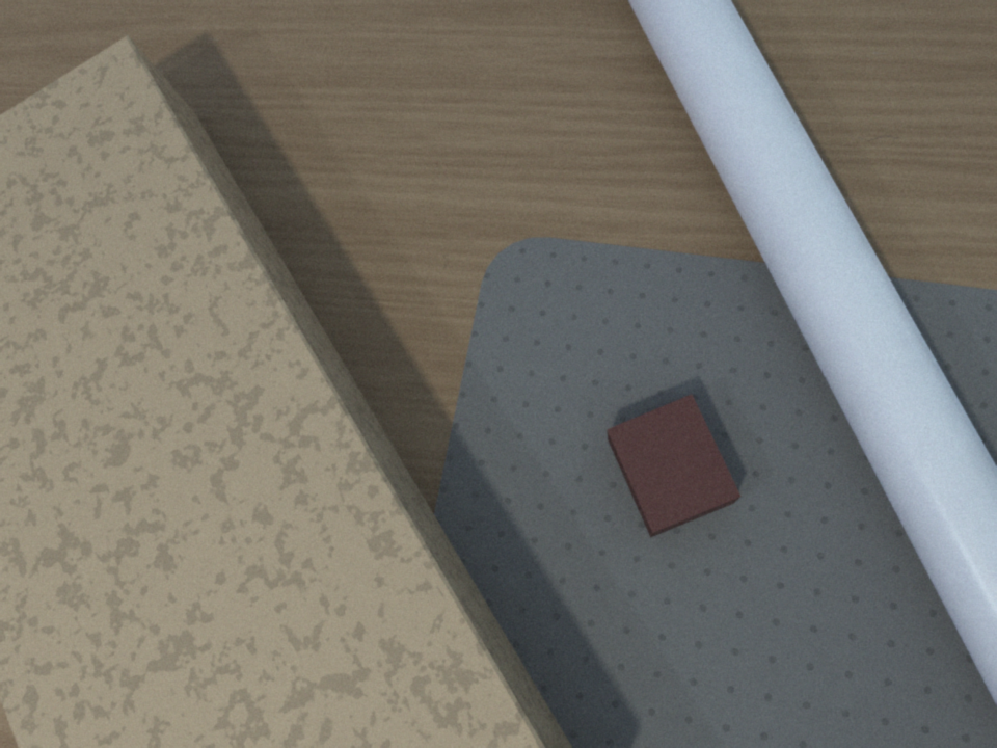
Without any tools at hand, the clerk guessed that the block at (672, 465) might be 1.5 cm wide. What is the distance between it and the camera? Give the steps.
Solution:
Real size ≈ 2.4 cm
Endpoints: (627, 485), (715, 446)
Size in the image = sqrt((715 - 627)^2 + (485 - 446)^2) = 96 px
Focal length ≈ 860 px
Distance from the camera = focal length * real size / size in the image = 860 * 2.4 / 96 = 21.5 cm
